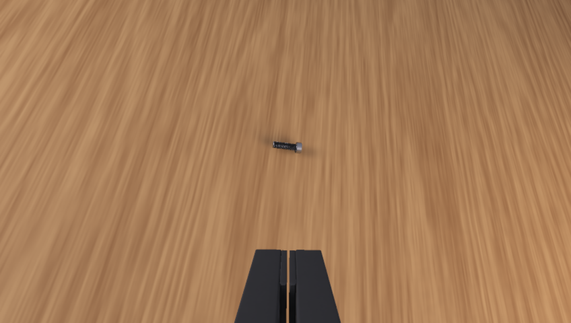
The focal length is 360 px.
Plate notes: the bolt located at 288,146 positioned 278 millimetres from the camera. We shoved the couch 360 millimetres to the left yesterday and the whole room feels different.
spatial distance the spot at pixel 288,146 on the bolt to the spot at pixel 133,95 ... 126 millimetres
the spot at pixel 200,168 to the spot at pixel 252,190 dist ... 40 millimetres
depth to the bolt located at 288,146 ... 278 millimetres
